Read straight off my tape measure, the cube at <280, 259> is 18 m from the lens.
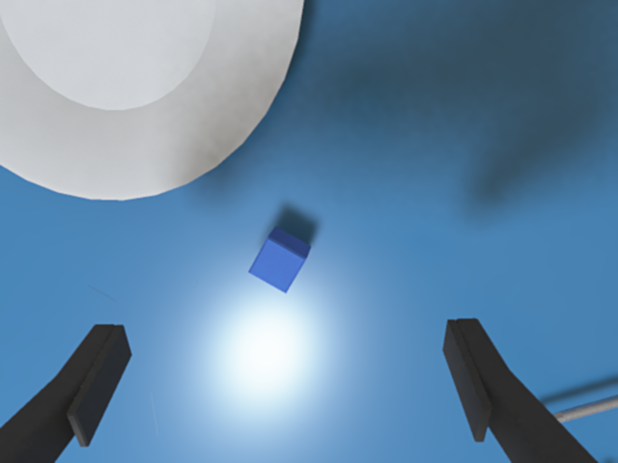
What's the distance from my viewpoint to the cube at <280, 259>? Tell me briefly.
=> 18 m can't be right. It looks like about 18 centimetres.
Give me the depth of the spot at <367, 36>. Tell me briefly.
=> Maybe 17.2 centimetres.
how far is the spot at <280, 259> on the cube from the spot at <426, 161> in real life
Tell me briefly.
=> It comes to 7 centimetres.
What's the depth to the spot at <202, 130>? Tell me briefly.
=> The camera is 17.5 centimetres from the spot at <202, 130>.
